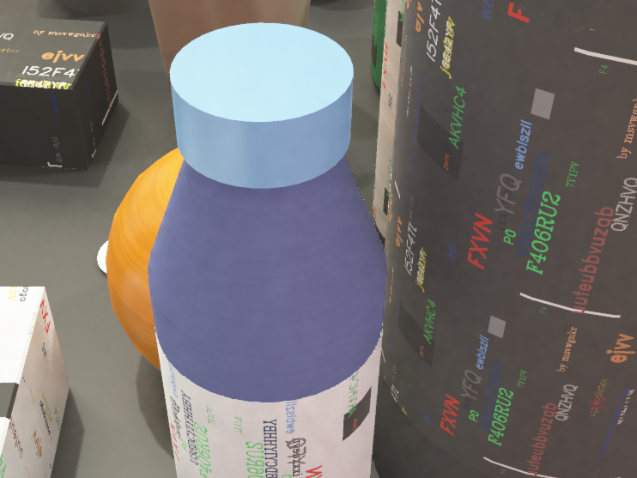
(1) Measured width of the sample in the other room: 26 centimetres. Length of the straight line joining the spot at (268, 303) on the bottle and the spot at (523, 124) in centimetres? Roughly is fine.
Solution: 5 centimetres
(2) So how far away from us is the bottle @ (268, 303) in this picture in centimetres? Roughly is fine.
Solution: 17 centimetres
